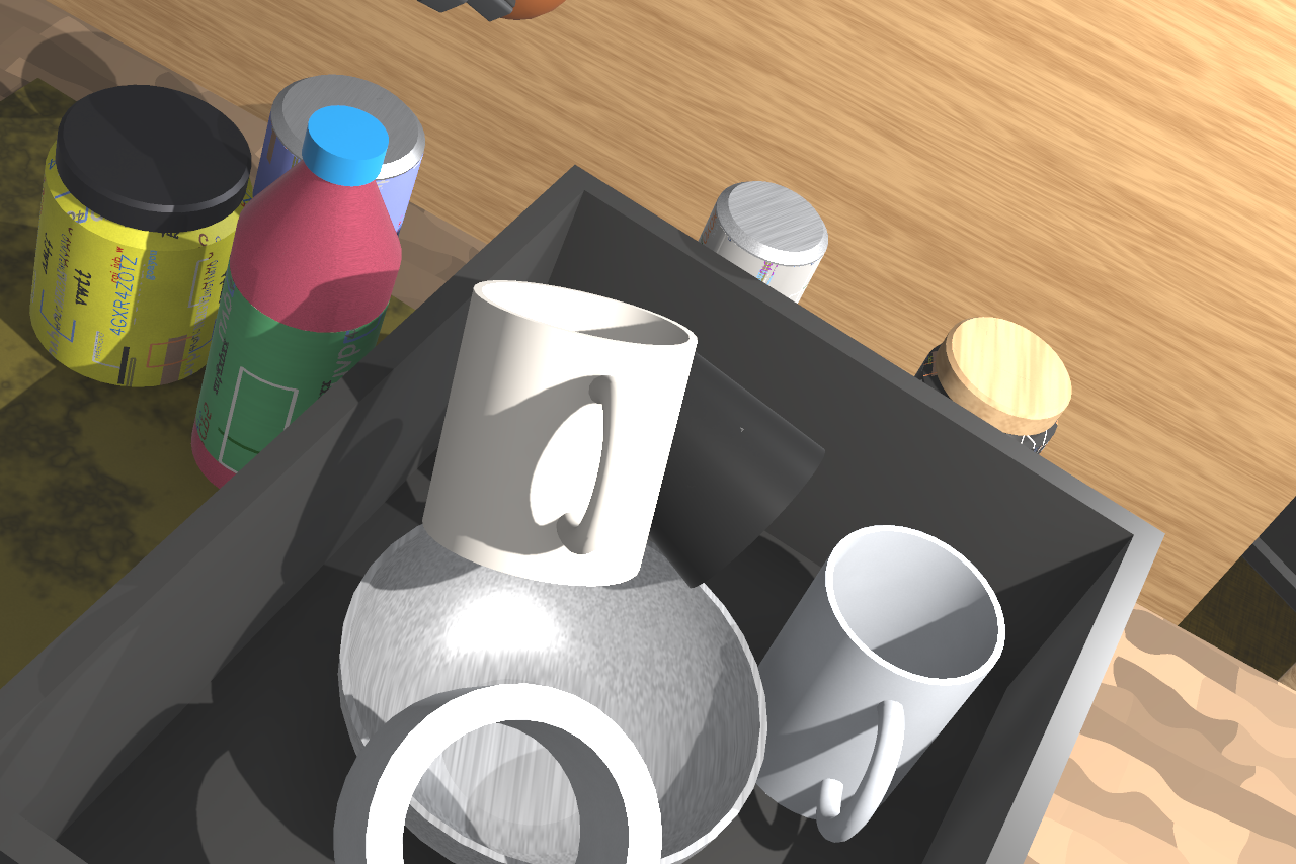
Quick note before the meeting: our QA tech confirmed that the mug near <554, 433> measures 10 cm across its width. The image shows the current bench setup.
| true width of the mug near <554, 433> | 10 cm. |
